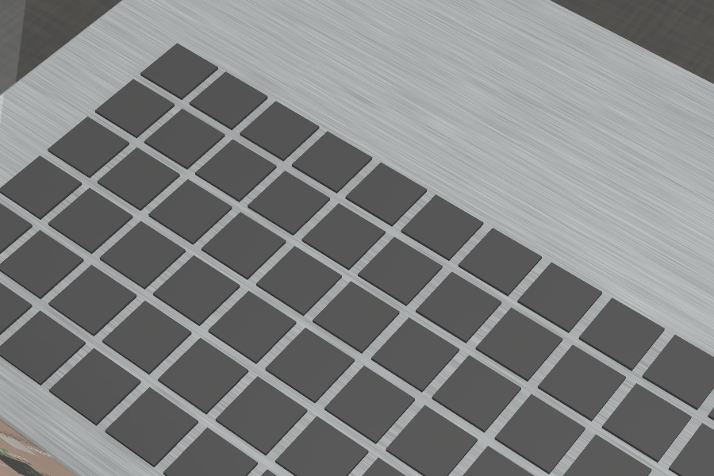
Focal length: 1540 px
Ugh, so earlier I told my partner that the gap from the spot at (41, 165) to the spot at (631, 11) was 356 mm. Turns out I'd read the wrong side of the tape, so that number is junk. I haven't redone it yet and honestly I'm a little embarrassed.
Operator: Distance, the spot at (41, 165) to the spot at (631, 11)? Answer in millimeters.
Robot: Estimated: 192 mm.
